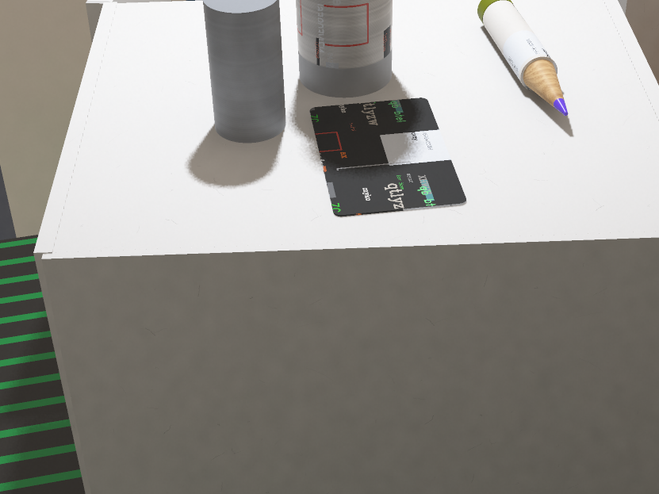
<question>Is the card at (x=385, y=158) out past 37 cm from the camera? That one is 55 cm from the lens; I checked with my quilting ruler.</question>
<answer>yes</answer>
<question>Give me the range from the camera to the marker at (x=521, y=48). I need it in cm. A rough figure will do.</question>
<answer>~60 cm</answer>
